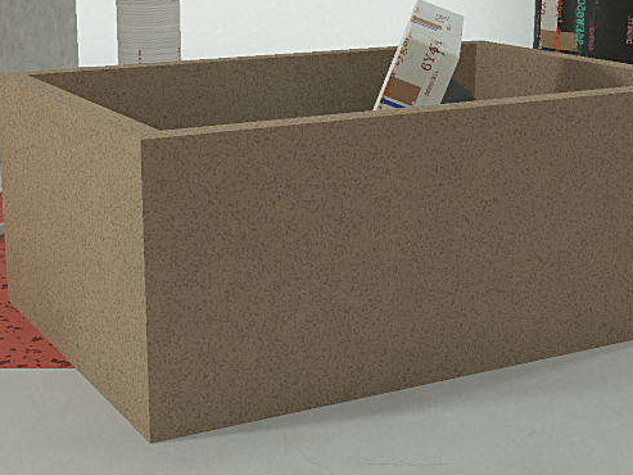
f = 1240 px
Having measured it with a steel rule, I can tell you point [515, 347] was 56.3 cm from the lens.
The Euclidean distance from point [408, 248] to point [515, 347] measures 8 cm.
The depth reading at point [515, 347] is 56.3 cm.
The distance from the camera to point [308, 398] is 51.4 cm.
